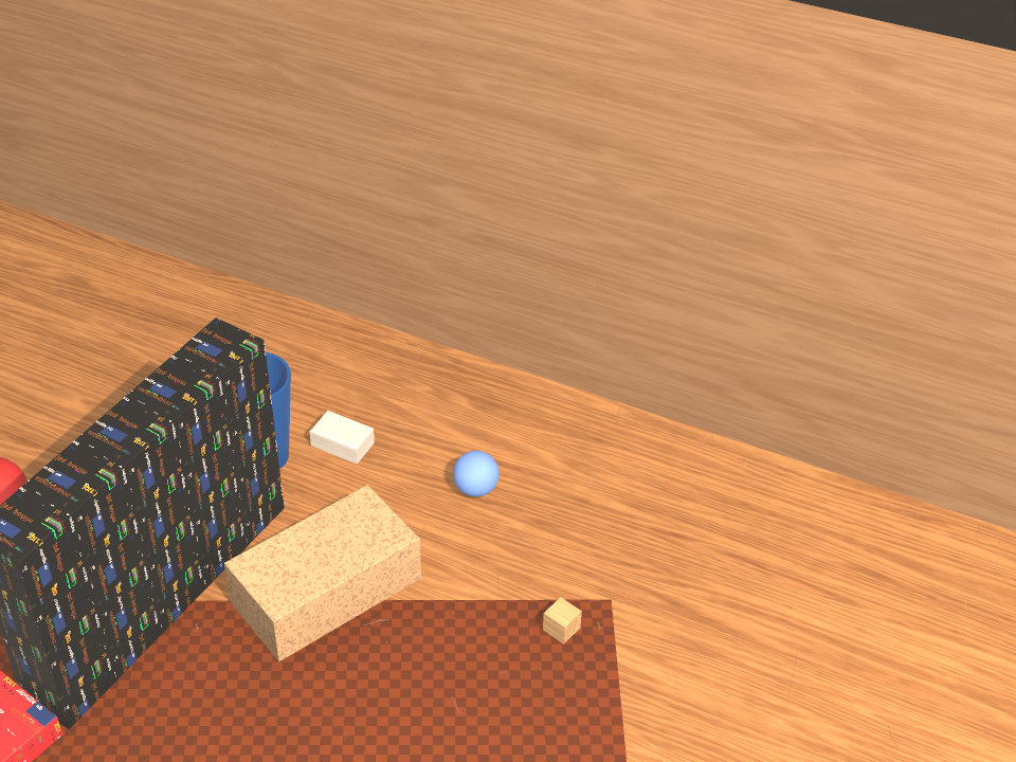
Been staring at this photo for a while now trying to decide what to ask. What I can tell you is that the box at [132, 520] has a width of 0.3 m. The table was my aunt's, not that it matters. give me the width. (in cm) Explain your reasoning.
True span ≈ 30.0 cm (from the question)
There's nothing to calculate: the width is 30.0 cm.
